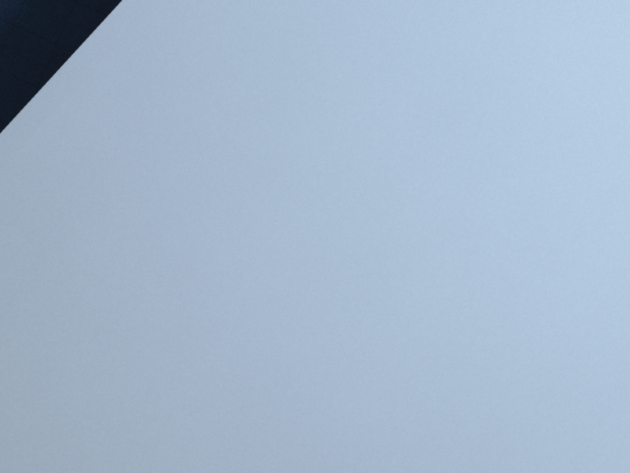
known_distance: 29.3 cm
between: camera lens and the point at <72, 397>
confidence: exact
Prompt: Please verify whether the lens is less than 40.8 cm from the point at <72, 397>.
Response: Yes

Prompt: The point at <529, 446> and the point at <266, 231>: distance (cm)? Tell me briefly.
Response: I get 5 cm.

